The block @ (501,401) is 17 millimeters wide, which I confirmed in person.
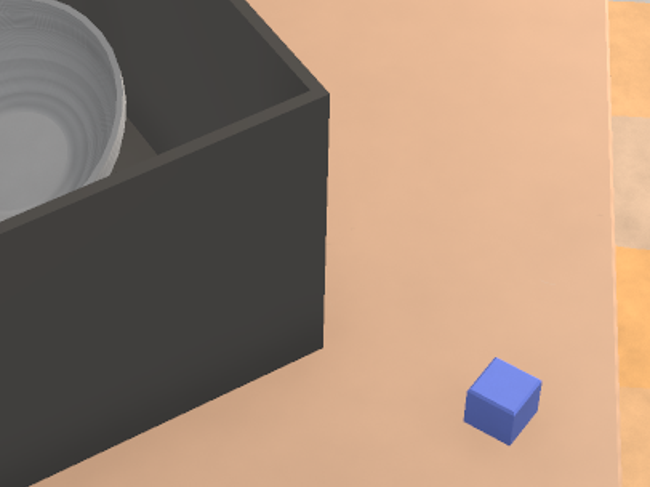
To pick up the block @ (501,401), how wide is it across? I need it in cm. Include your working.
Physical size: about 1.7 cm (as stated)
There's nothing to calculate: the width is 1.7 cm.
